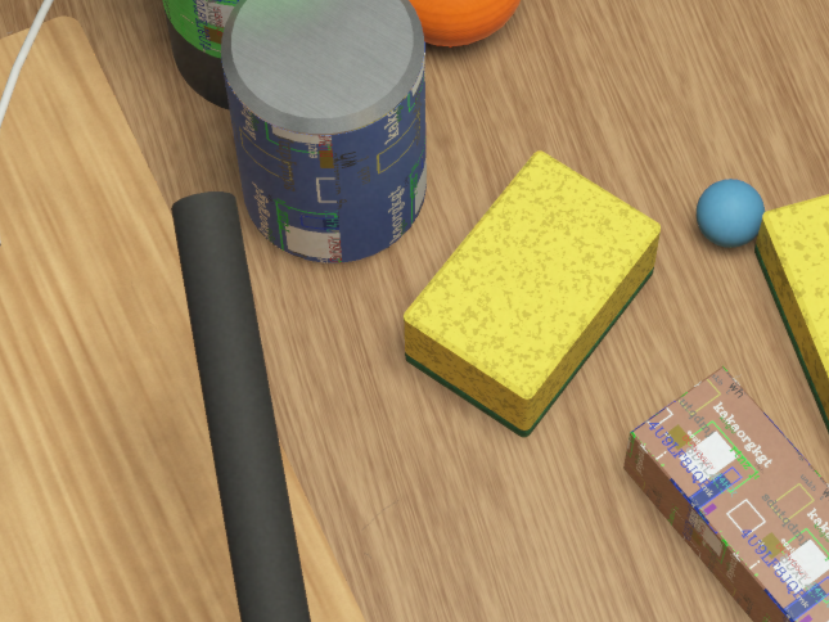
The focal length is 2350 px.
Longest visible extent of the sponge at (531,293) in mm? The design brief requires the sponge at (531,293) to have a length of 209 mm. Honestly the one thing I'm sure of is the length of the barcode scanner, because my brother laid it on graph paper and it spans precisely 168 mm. 96
